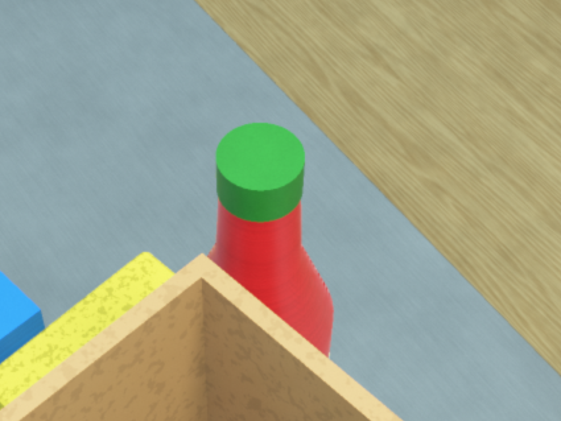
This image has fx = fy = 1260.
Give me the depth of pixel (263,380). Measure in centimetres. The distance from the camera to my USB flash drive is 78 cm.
Approx. 41.7 cm.
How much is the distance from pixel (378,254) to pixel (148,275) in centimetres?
Approx. 12.9 cm.
